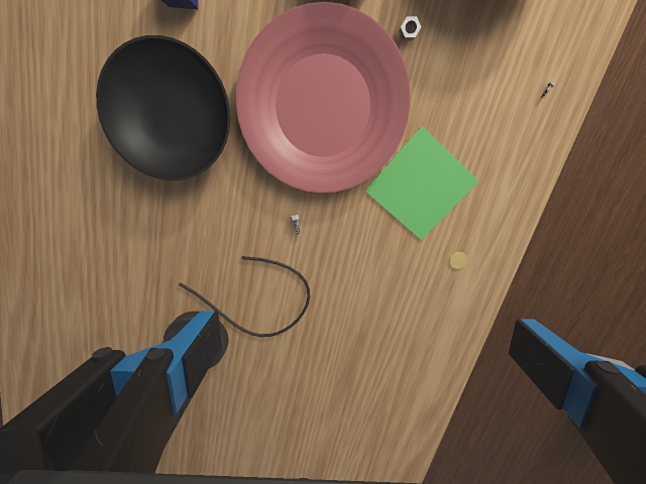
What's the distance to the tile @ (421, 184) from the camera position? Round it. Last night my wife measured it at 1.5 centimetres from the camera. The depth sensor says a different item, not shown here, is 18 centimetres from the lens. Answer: It looks closer to 37 centimetres, so I'd double-check that 1.5 centimetres.
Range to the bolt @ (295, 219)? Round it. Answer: 38 centimetres.
